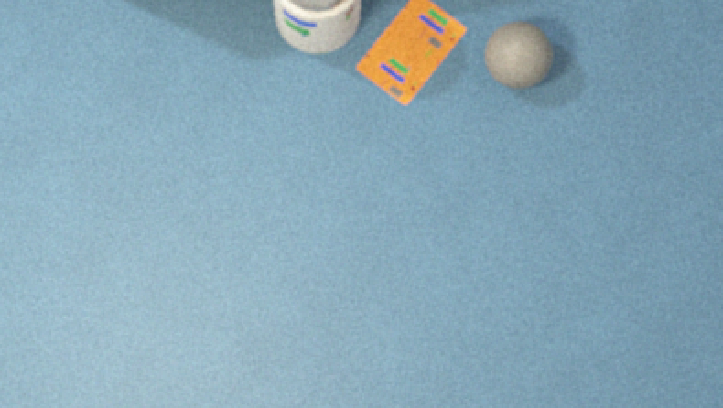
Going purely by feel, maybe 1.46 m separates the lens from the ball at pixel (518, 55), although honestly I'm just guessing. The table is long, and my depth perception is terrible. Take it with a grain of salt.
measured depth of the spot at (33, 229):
1.96 m.
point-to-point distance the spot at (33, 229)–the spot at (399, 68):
0.33 m.
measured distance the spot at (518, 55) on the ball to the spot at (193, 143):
0.28 m.
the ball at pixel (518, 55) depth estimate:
1.94 m.
